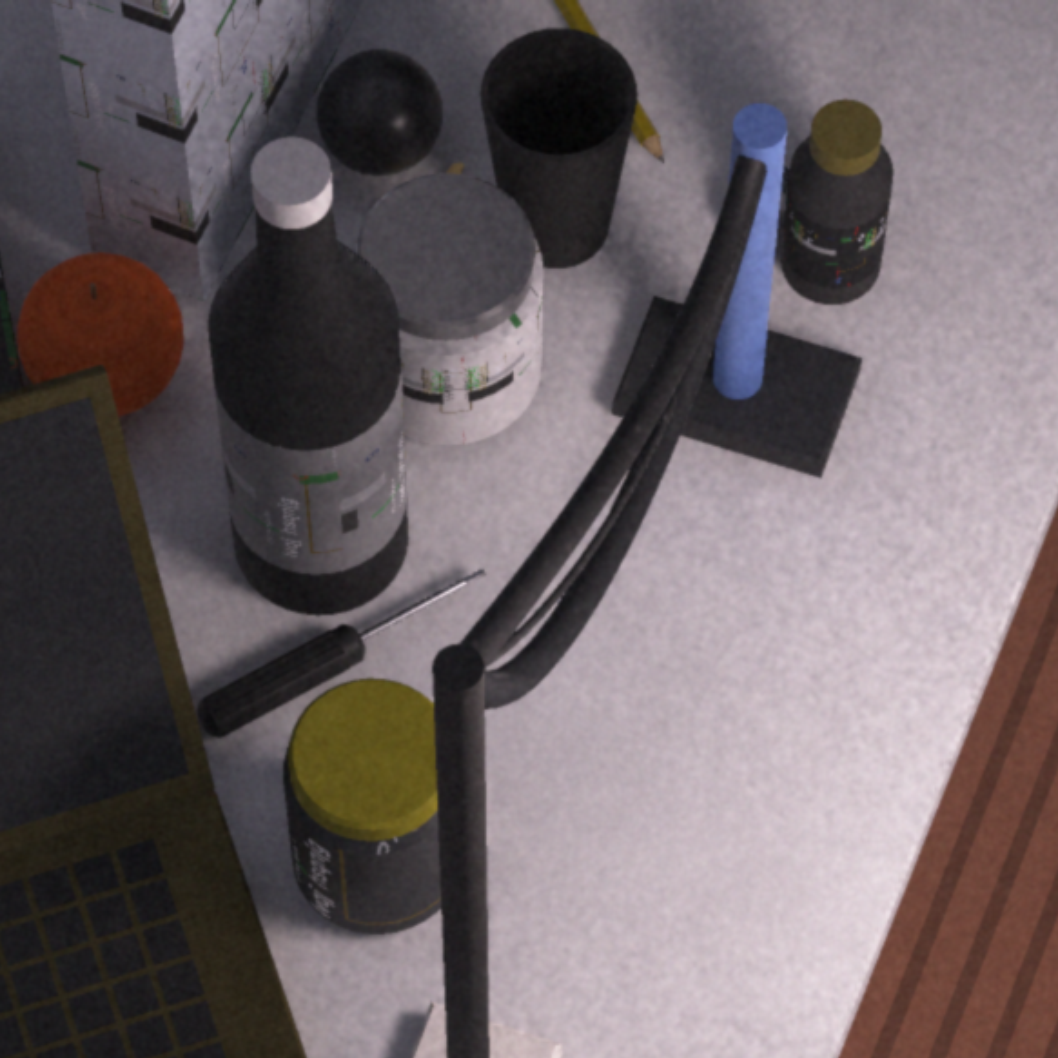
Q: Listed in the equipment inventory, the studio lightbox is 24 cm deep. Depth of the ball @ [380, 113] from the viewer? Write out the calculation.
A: Physical size ≈ 5.5 cm
Edge pixels: (316, 112), (441, 112)
Size in the image = 441 - 316 = 125 px
Focal length ≈ 4630 px
Depth = focal length × physical size / size in the image = 4630 × 5.5 / 125 = 203.7 cm
